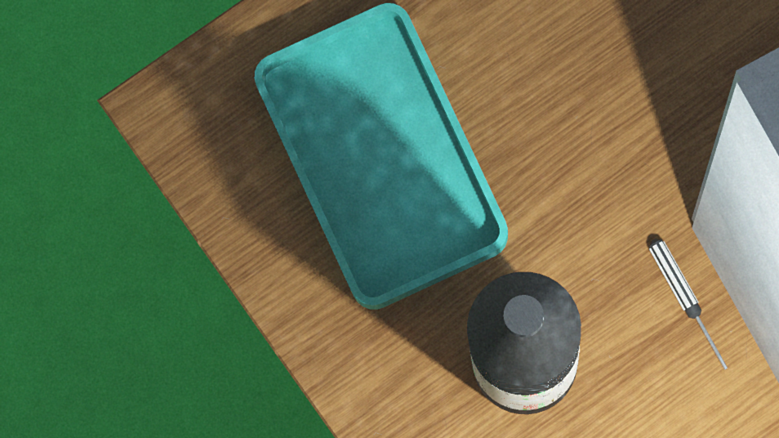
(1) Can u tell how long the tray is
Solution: 0.23 metres
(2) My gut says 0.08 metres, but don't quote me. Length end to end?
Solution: 0.23 metres
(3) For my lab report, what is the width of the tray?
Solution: 0.14 metres
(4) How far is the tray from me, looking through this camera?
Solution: 2.73 metres
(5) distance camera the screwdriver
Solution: 2.7 metres
